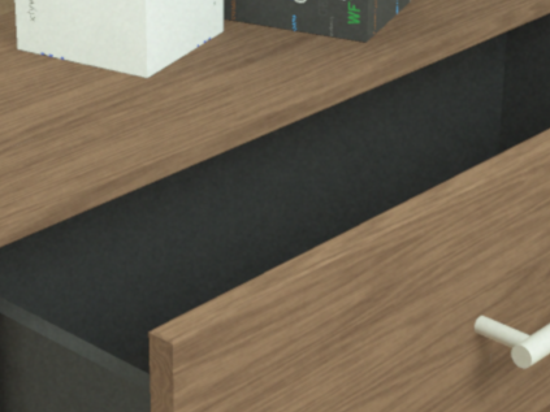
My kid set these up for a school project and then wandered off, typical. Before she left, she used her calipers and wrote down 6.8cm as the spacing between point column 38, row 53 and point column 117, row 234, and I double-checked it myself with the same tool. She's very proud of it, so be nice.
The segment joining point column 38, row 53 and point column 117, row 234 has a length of 6.8cm.
